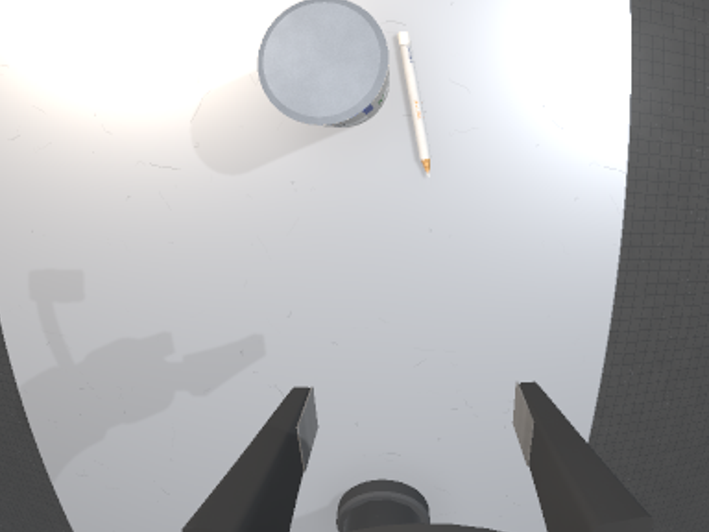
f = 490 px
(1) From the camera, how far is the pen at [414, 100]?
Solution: Maybe 33.3 cm.
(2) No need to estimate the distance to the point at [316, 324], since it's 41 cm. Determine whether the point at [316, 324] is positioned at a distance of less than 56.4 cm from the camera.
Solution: yep
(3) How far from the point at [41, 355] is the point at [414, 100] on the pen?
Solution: I get 44.5 cm.
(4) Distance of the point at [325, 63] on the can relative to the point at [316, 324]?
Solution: It comes to 23.2 cm.
